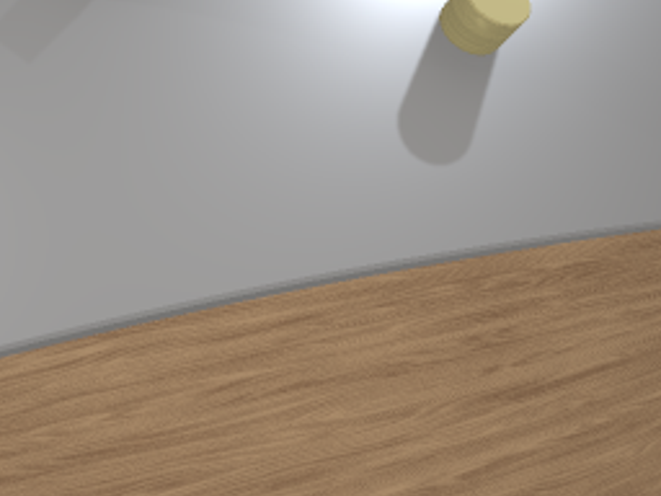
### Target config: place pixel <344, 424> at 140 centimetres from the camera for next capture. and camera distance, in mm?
1005 millimeters

